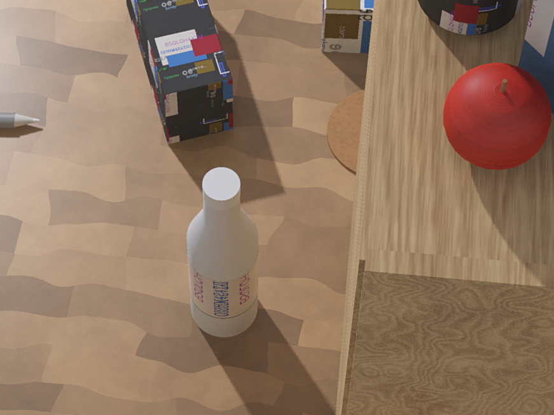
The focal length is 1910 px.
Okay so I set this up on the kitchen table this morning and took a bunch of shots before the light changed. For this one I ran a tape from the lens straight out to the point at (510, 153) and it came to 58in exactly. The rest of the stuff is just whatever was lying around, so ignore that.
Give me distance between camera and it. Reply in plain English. The scene depth at the point at (510, 153) is 58in.
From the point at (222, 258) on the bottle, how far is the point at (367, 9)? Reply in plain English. From the point at (222, 258) on the bottle to the point at (367, 9) it is 18.2in.
